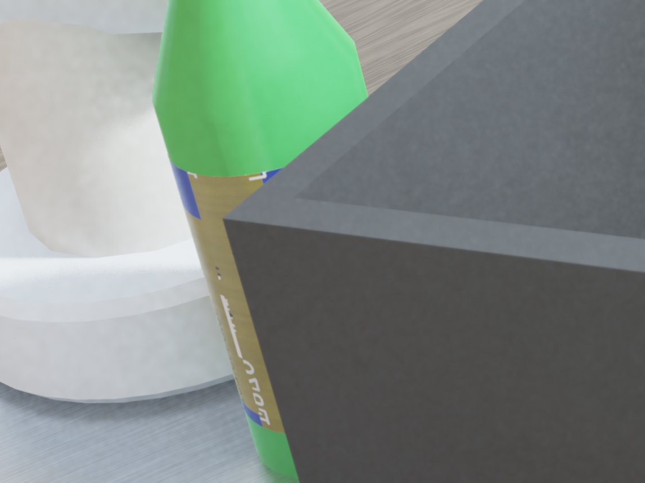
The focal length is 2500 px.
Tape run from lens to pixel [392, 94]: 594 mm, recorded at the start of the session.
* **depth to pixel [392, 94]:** 594 mm.
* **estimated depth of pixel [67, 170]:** 737 mm.
